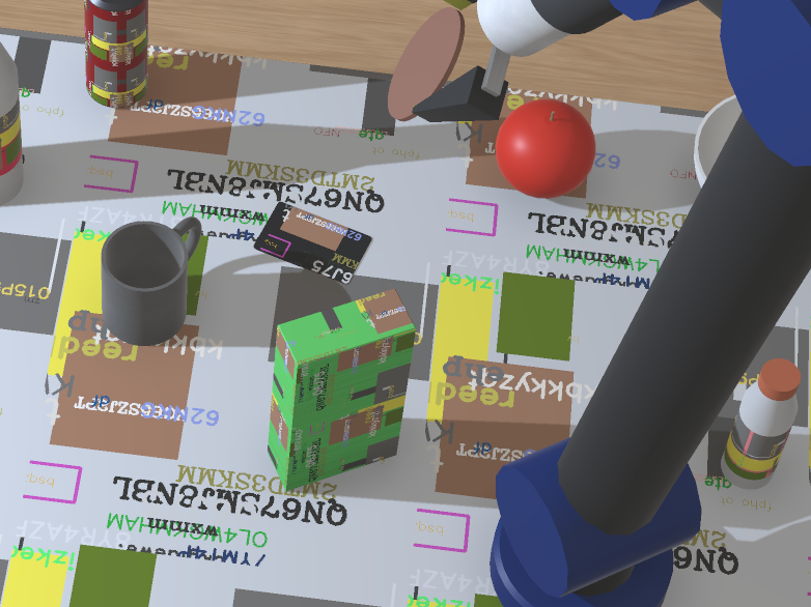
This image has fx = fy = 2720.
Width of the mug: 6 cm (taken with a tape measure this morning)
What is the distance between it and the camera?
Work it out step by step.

Physical span: about 6.0 cm (your figure)
Opposite edges: (102, 281), (187, 281)
Span in the image = 187 - 102 = 85 px
Distance = focal length * physical span / span in the image = 2720 * 6.0 / 85 = 192.0 cm
